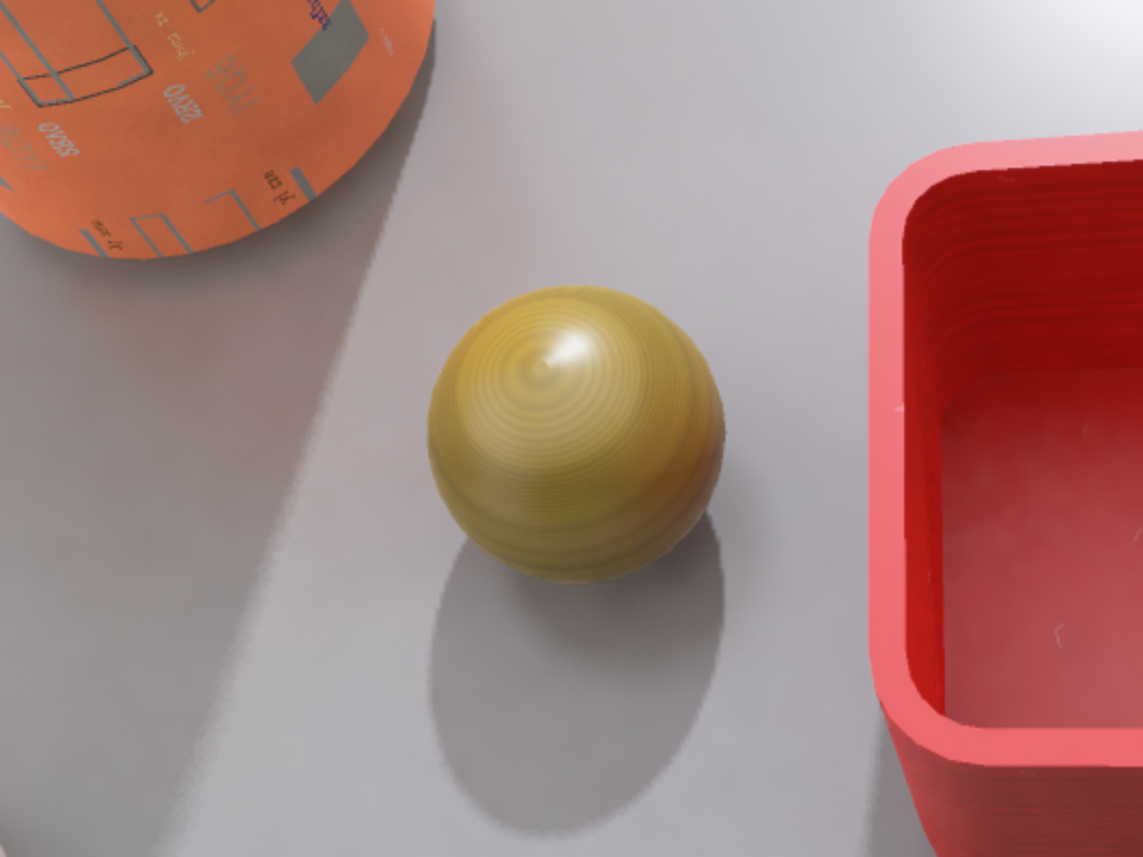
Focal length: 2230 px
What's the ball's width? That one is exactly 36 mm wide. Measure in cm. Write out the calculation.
Actual size ≈ 3.6 cm (your figure)
No estimate is needed, so the answer is 3.6 cm.
